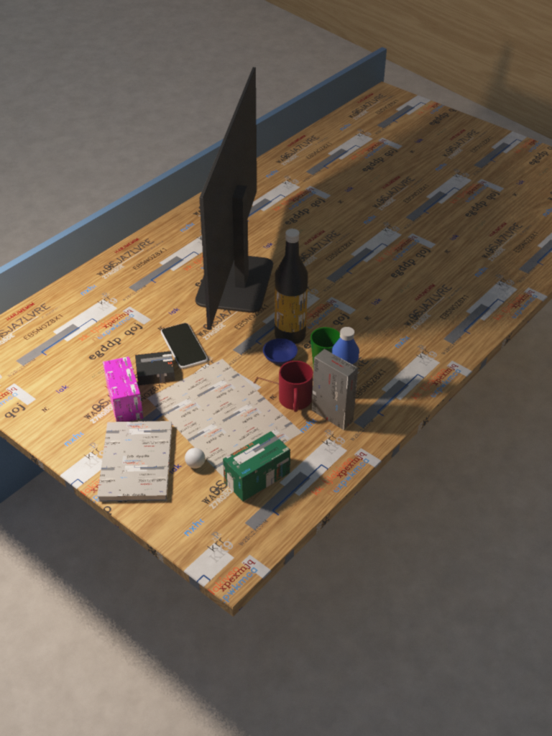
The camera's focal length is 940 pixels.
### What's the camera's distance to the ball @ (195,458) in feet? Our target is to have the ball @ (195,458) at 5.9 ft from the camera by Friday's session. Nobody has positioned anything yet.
~6.4 ft.

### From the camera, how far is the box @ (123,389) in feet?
~6.7 ft.

